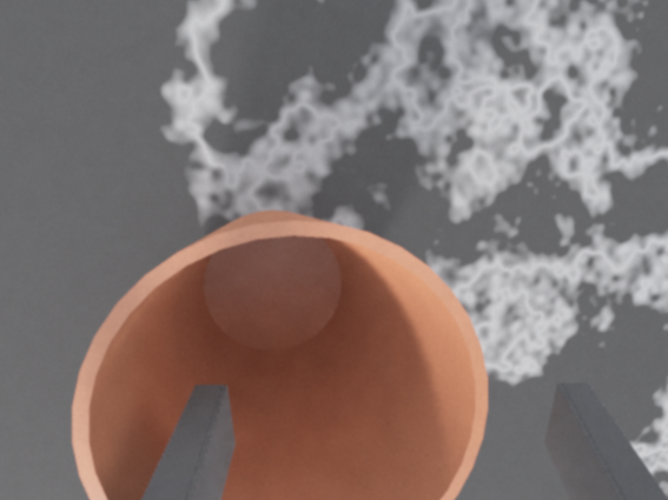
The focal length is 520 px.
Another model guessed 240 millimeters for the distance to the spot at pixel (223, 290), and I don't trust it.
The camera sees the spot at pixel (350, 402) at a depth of 172 millimeters.
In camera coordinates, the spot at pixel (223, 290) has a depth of 211 millimeters.
